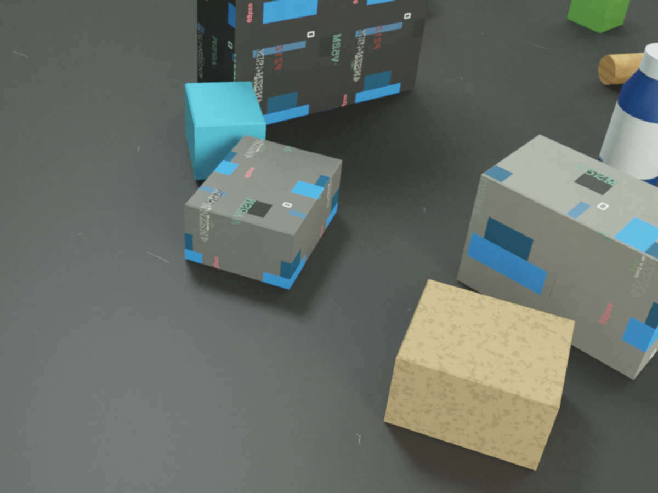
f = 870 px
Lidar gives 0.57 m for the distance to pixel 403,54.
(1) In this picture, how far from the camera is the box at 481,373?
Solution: The camera is 0.33 m from the box at 481,373.
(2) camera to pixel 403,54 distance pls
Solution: The depth is 0.57 m.
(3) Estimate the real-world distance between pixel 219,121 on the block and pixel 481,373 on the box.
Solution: Straight line: 0.21 m.
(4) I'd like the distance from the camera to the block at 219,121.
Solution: 0.47 m from the camera.
